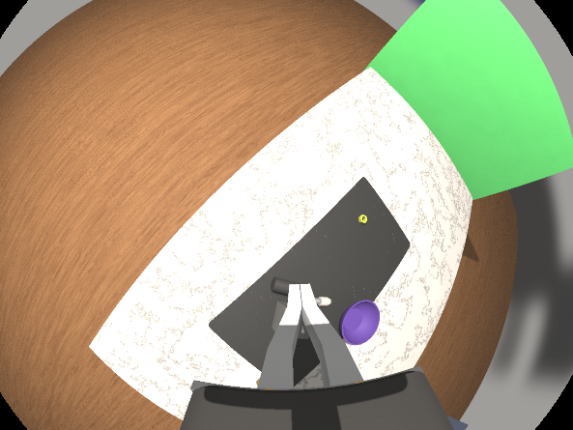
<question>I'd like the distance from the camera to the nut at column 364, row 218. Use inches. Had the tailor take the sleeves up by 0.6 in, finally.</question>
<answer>16.4</answer>
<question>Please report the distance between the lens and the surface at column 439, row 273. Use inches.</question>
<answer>18.9</answer>
